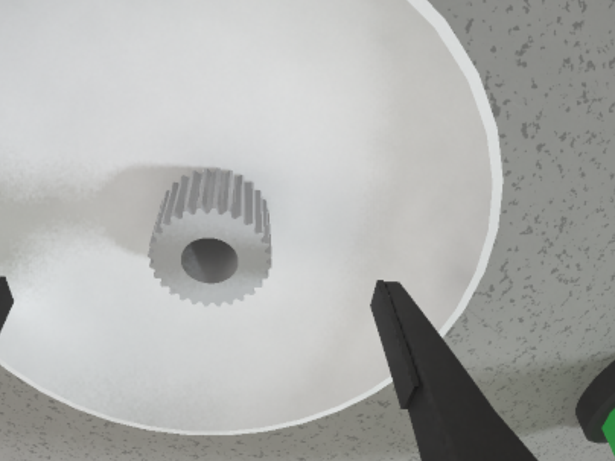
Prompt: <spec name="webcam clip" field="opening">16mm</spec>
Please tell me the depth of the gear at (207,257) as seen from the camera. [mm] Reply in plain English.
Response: Somewhere near 144mm.

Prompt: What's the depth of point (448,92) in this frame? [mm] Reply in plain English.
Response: It's 107mm away.

